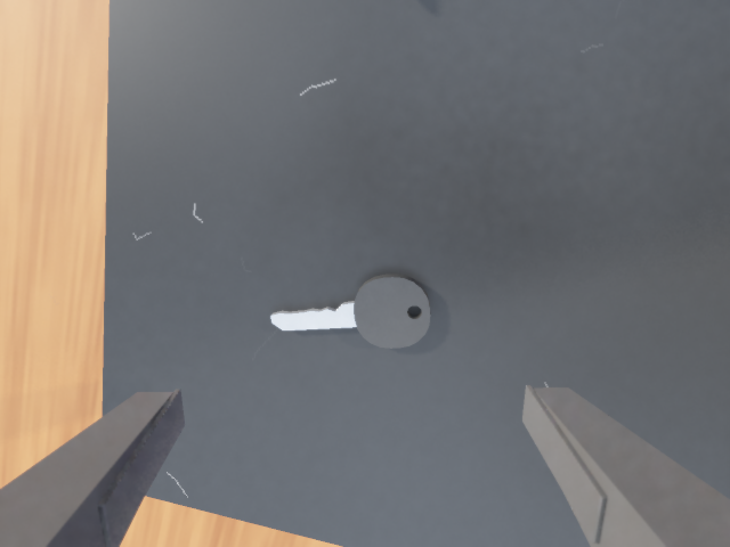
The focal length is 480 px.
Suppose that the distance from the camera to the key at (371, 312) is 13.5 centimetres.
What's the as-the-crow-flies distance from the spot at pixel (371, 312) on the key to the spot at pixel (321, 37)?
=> Roughly 7.2 centimetres.
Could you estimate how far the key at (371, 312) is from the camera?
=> 13.5 centimetres.
